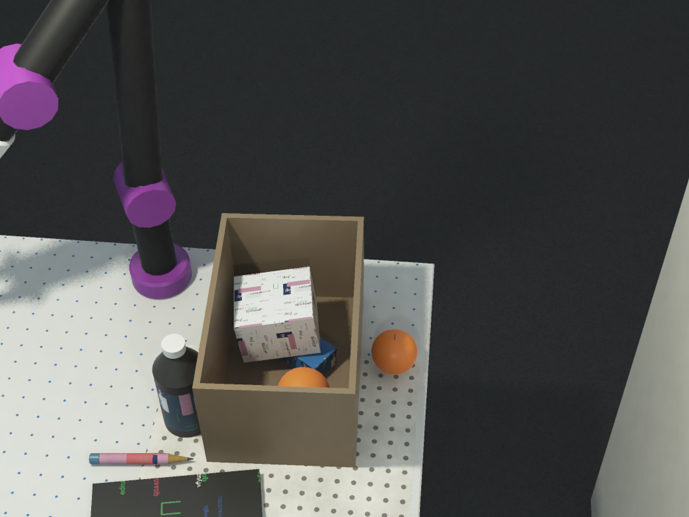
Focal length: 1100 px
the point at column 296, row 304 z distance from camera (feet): 5
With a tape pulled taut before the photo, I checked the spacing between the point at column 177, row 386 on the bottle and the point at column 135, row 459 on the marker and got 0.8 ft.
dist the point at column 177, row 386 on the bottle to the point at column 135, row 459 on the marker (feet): 0.8
